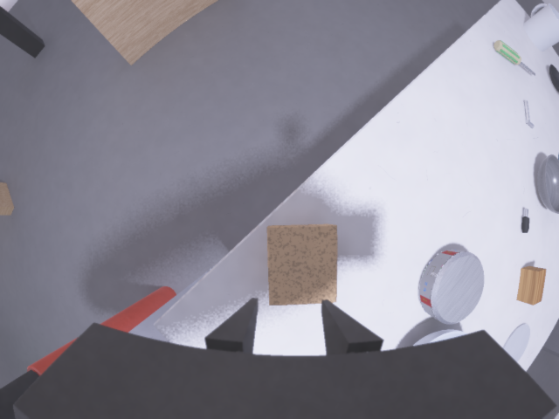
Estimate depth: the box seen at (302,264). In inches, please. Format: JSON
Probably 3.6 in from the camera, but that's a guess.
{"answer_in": 8}
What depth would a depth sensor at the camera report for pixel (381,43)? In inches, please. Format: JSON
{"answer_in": 36.2}
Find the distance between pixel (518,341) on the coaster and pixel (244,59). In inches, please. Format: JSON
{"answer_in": 48.3}
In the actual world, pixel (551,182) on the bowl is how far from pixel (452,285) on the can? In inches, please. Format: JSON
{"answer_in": 13.1}
